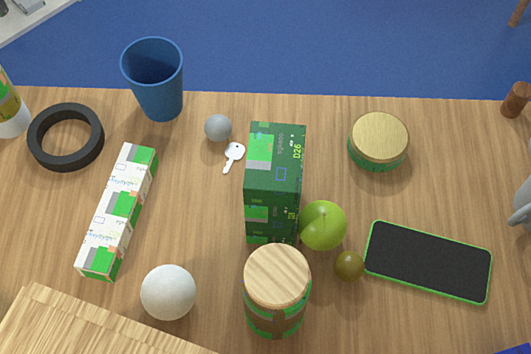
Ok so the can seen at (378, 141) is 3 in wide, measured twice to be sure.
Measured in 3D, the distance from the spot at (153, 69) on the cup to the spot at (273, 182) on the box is 11 in.
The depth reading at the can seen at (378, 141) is 29 in.
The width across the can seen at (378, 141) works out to 3 in.
